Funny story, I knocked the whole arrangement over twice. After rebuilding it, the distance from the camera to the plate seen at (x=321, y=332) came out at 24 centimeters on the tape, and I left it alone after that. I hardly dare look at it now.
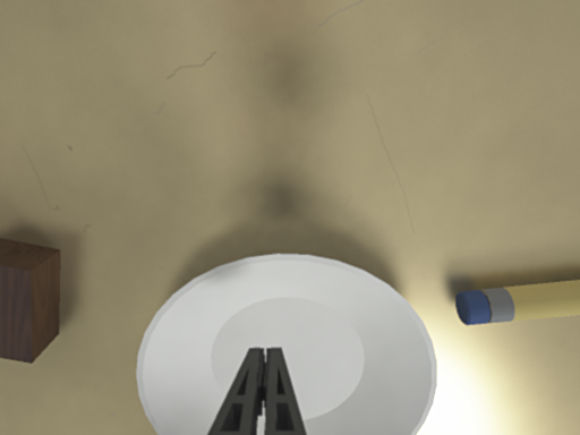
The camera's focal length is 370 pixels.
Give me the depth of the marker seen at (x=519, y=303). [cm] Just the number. 21.7
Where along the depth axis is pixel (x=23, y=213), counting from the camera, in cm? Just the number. 21.8
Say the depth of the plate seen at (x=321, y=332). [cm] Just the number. 24
